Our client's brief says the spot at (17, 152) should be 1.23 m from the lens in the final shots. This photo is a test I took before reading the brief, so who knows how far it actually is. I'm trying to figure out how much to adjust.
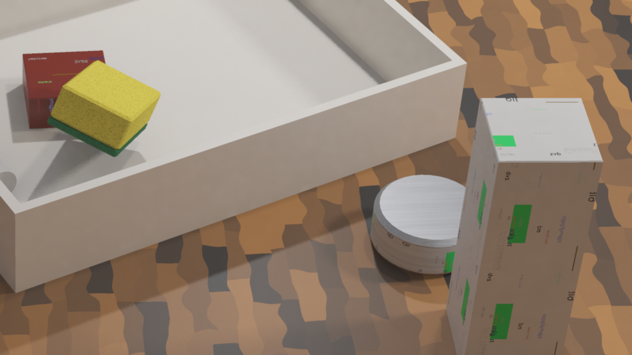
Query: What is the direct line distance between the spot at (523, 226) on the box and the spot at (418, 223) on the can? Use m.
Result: 0.17
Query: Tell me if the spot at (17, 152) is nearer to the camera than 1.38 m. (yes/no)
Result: no
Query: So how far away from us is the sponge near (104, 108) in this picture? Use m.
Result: 1.58
